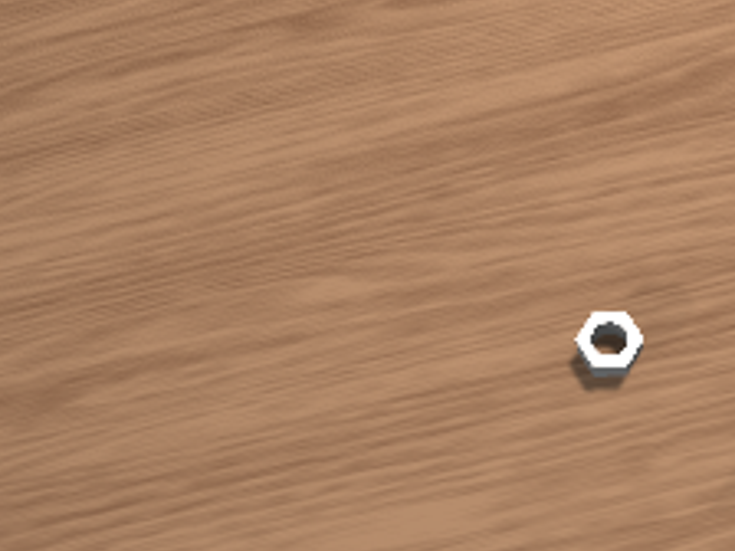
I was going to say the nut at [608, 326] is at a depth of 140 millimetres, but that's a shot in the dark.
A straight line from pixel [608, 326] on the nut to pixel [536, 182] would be 46 millimetres long.
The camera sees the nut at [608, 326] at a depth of 174 millimetres.
